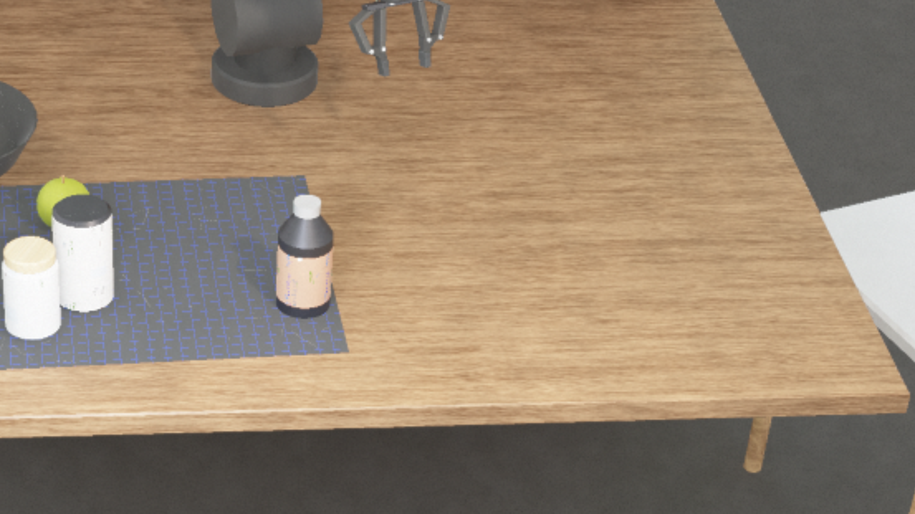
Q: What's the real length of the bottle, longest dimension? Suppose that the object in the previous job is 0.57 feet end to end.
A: 0.5 feet
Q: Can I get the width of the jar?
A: 0.2 feet
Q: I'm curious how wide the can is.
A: 0.2 feet
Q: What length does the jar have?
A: 0.4 feet
